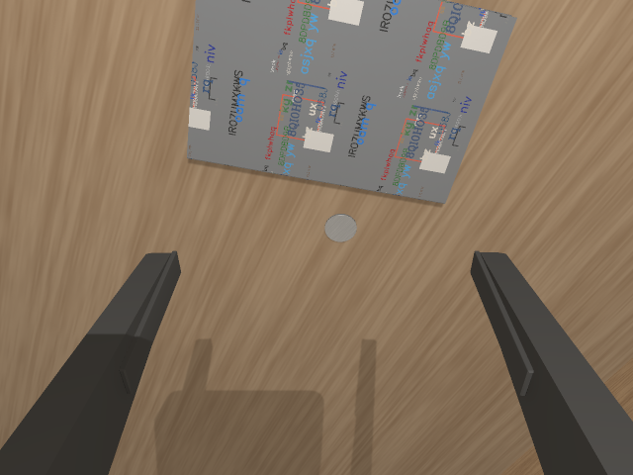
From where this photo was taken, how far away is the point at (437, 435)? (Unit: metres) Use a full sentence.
In camera coordinates, the point at (437, 435) has a depth of 0.5 meters.
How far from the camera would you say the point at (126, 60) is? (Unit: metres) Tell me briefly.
The scene depth at the point at (126, 60) is 0.298 meters.
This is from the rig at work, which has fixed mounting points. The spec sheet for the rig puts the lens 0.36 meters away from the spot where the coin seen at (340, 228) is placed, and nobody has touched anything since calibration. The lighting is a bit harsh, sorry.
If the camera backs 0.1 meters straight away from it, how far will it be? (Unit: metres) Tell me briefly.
That comes to 0.46 meters.
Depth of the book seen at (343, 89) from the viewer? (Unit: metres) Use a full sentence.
The book seen at (343, 89) is at a depth of 0.297 meters.
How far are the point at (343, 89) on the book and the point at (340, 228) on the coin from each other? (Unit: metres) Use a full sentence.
Measured point to point, the point at (343, 89) on the book and the point at (340, 228) on the coin are 0.104 meters apart.
